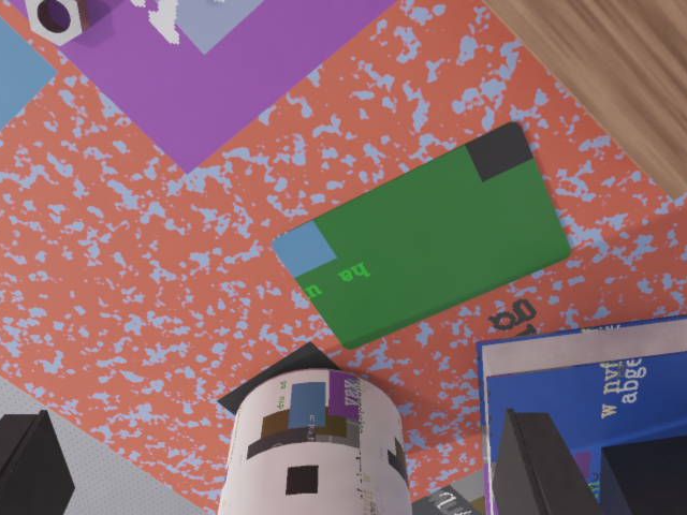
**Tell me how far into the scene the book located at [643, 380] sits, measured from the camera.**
around 206 mm

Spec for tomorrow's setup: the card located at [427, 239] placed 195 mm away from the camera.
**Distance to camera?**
around 197 mm

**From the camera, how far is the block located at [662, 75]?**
around 146 mm

